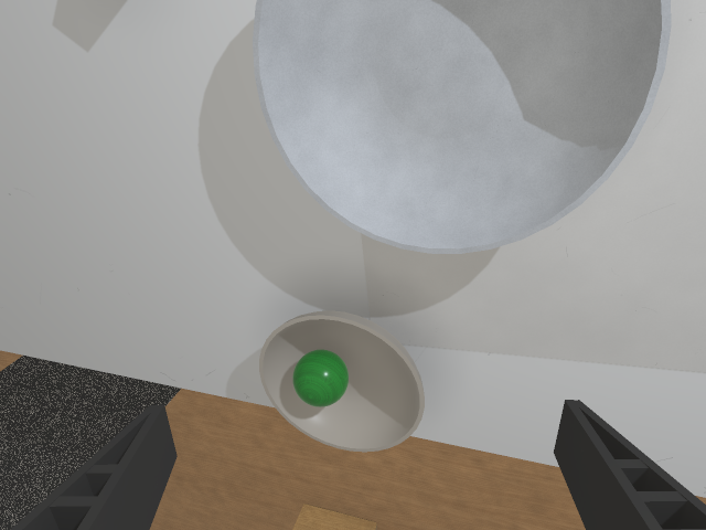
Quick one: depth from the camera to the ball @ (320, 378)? 320 millimeters
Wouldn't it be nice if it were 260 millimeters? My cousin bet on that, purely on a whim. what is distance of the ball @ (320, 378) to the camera 320 millimeters
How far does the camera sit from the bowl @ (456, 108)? 251 millimeters
